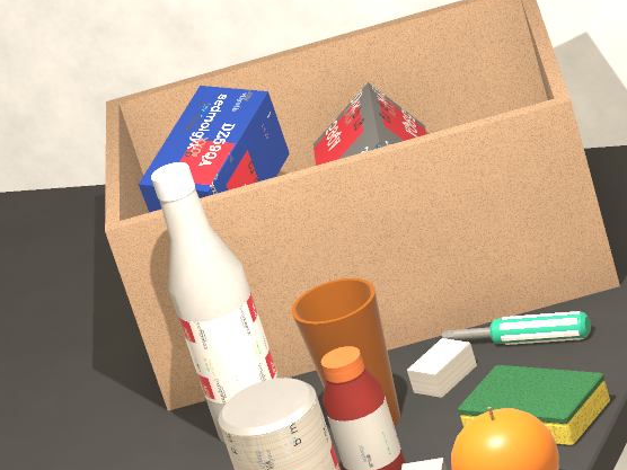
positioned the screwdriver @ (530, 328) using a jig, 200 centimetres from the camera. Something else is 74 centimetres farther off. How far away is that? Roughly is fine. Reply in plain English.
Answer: Going by the figure you gave, it's 274 centimetres.
